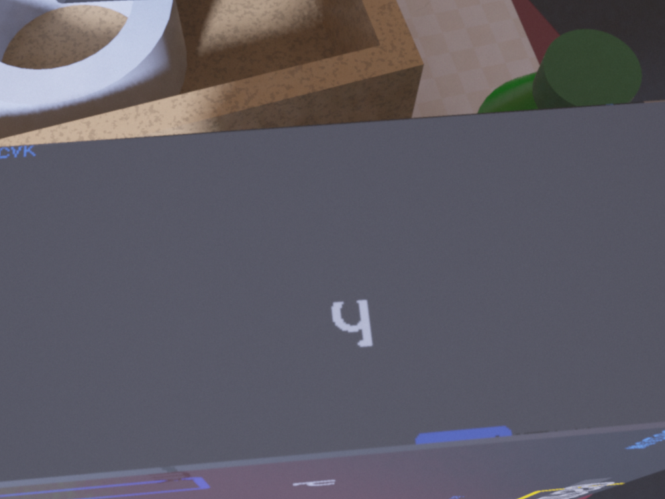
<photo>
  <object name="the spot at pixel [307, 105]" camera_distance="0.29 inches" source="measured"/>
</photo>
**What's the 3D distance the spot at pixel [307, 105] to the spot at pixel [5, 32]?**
7.1 inches

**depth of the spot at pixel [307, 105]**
It looks closer to 12.6 inches, so I'd double-check that 0.29 inches.

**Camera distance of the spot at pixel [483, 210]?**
I'd say 5.8 inches.

